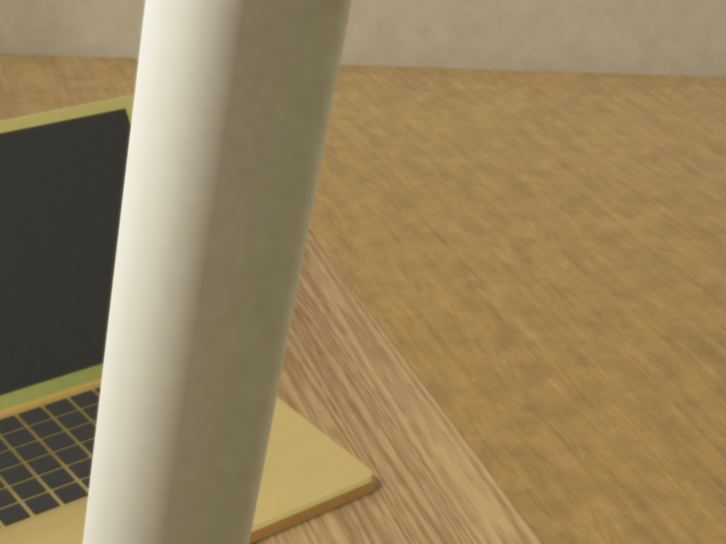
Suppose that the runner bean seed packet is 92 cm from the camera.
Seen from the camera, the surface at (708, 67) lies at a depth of 397 cm.
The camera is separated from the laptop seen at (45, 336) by 95 cm.
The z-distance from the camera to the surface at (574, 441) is 220 cm.
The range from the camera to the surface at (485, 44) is 397 cm.
